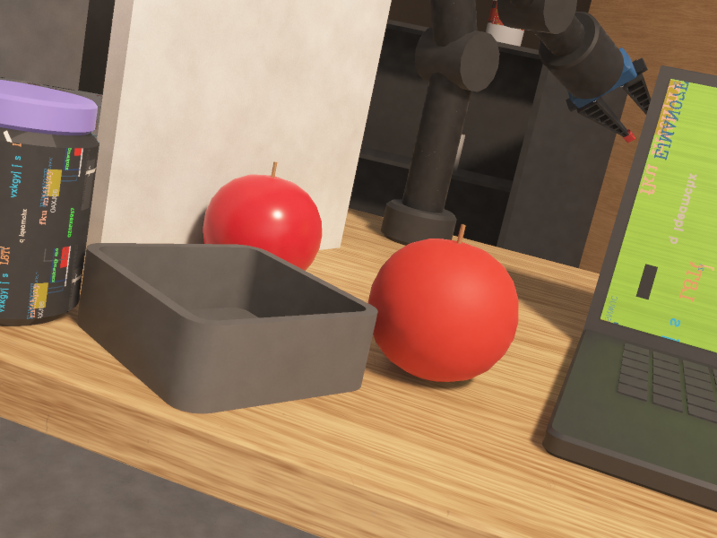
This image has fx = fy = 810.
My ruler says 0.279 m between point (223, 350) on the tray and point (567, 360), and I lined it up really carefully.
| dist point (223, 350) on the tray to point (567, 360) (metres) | 0.279 |
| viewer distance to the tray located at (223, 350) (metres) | 0.35 |
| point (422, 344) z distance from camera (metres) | 0.419 |
